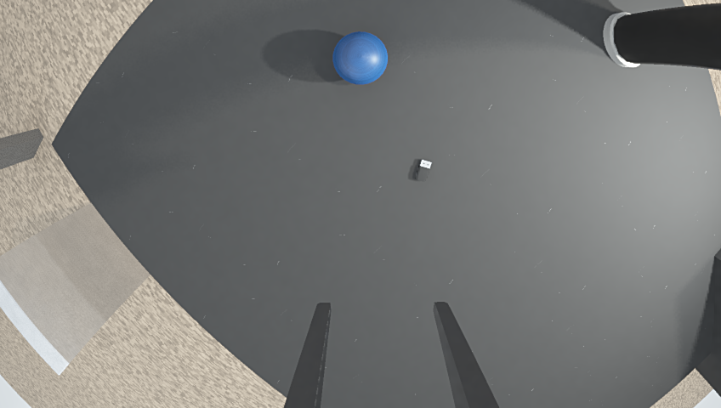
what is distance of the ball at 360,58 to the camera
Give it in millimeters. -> 367
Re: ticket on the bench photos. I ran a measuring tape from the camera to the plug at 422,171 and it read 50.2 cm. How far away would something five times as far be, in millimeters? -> 2510
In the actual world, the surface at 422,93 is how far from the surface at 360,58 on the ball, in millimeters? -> 123
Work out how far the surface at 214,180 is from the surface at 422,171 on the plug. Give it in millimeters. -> 323
